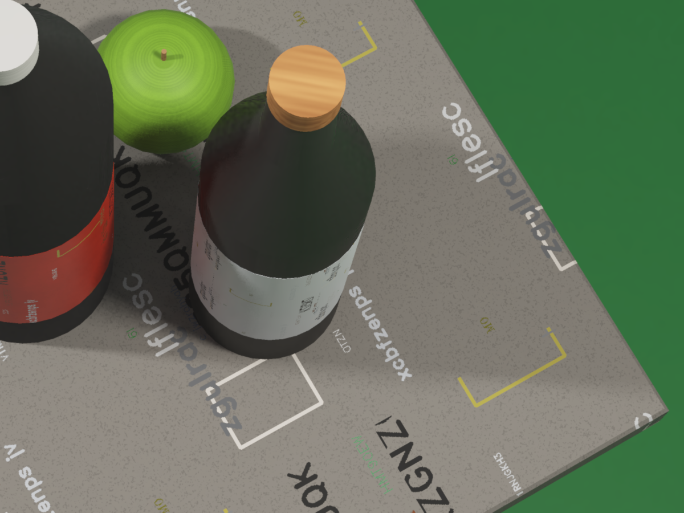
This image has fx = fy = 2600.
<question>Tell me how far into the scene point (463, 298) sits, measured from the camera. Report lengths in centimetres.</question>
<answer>The distance from the camera to point (463, 298) is 130.9 centimetres.</answer>
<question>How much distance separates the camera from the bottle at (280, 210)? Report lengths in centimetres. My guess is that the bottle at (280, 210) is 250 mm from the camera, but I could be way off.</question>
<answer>The z-distance from the camera to the bottle at (280, 210) is 109 centimetres.</answer>
